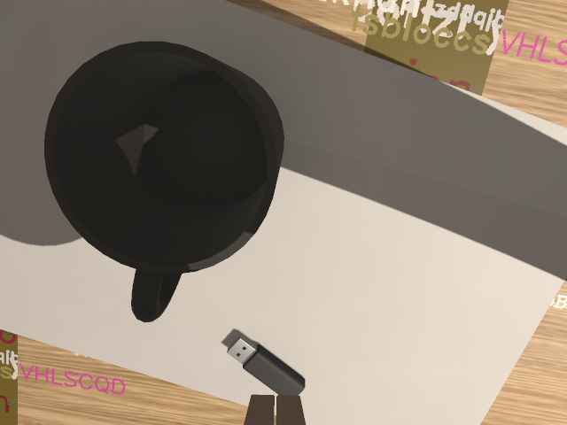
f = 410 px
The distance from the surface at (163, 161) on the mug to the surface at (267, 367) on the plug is 123 millimetres.
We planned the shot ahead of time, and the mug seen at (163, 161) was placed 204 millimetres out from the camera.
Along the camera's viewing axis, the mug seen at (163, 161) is 204 millimetres out.
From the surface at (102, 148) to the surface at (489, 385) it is 238 millimetres.
